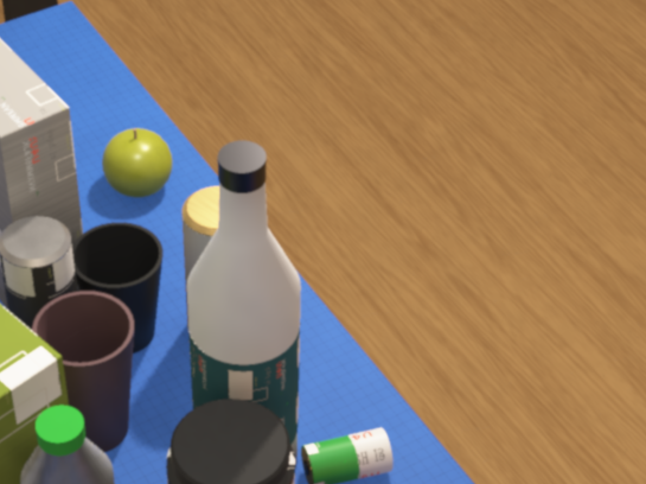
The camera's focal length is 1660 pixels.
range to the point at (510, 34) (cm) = 302.7
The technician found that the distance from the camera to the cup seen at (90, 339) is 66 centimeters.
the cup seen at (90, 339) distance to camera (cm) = 66
